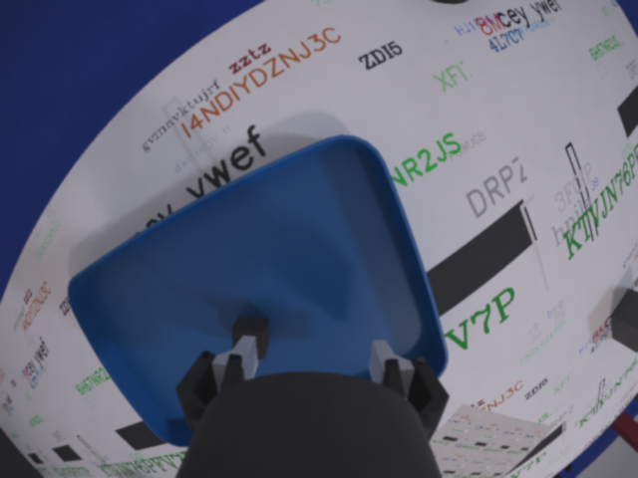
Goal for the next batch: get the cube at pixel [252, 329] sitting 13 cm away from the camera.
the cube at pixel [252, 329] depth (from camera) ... 16 cm
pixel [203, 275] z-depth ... 17 cm
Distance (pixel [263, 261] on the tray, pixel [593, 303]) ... 33 cm
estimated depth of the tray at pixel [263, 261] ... 17 cm
